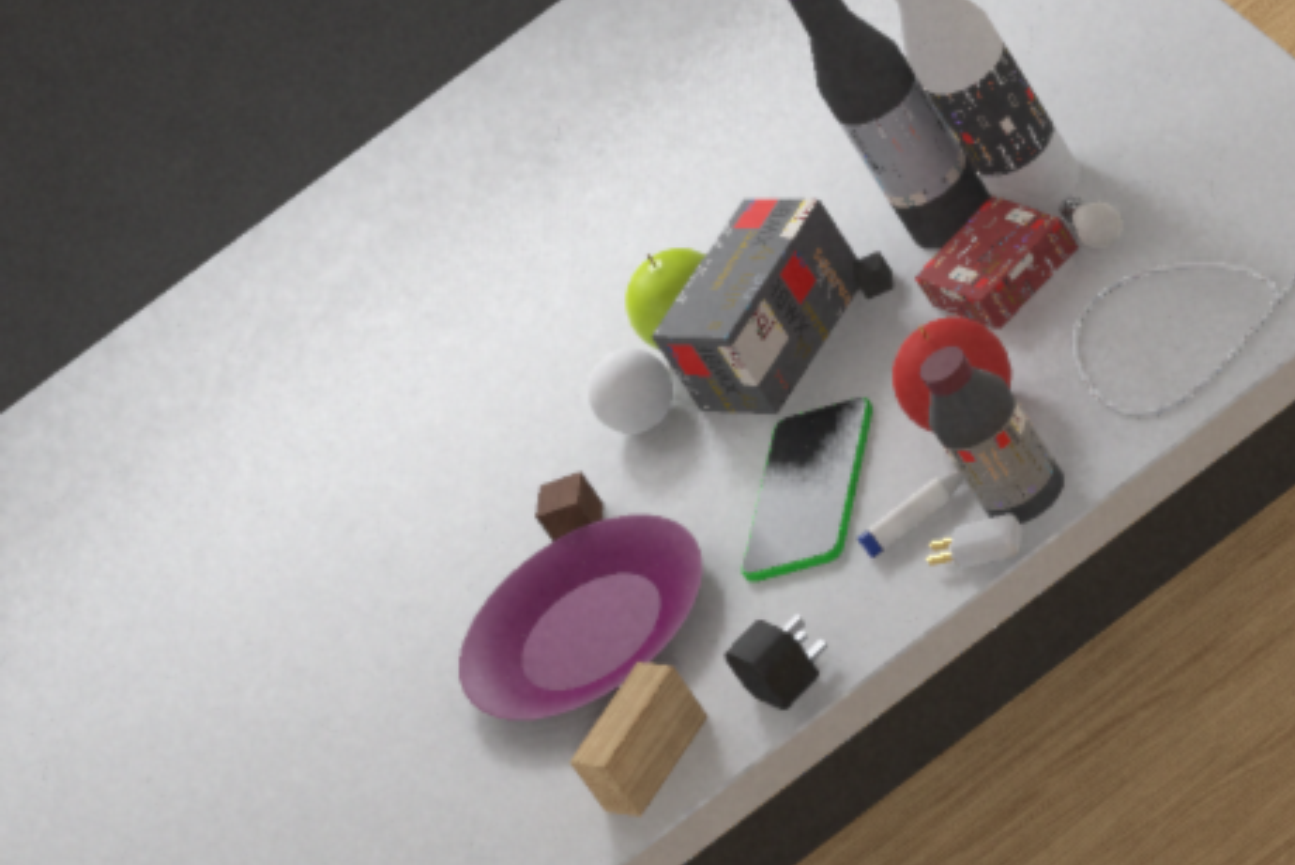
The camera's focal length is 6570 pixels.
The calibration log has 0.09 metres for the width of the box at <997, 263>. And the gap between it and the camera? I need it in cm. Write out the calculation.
Real span ≈ 9.0 cm, as given
Edge pixels: (947, 312), (1045, 214)
Span in the image = √((1045 - 947)² + (312 - 214)²) = 139 px
Distance from the camera = focal length · real span / span in the image = 6570 · 9.0 / 139 = 425.4 cm
